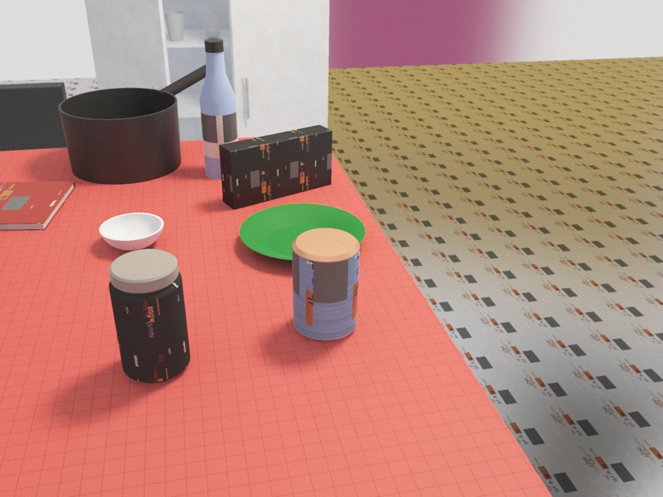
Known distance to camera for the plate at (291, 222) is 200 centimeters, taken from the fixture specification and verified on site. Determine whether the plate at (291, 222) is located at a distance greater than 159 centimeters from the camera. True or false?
True

